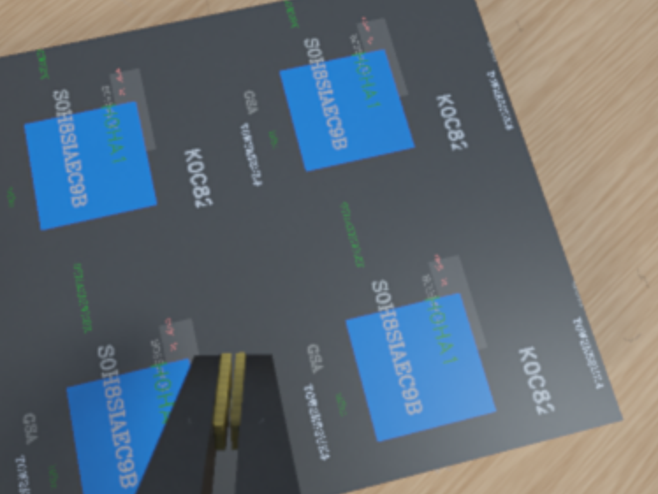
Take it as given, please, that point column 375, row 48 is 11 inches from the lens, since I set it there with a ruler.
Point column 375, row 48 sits 11 inches from the camera.
